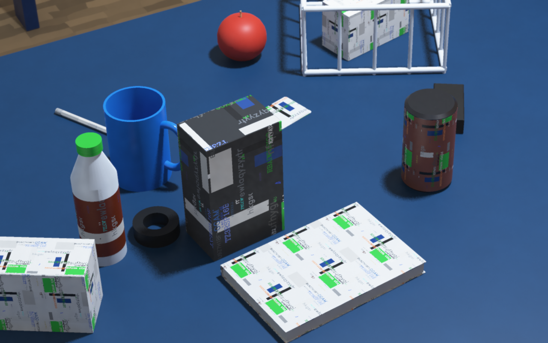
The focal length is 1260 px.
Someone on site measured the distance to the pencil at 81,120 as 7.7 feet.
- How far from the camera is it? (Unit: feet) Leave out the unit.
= 7.7
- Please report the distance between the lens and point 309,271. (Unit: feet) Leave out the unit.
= 6.5
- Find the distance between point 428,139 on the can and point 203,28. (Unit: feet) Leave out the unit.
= 2.3
